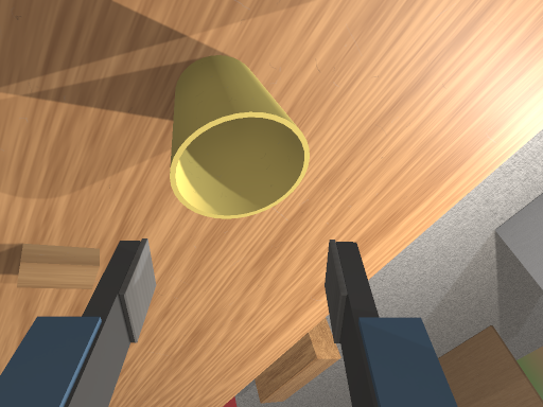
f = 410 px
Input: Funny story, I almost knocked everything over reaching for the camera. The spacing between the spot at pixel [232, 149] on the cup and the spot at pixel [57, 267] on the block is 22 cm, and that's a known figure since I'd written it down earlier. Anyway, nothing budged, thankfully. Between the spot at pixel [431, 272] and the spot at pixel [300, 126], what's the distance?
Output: about 242.9 cm
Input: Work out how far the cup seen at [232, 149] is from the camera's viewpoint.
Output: about 34.7 cm
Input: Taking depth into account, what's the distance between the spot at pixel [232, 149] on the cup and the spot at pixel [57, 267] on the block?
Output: 22 cm
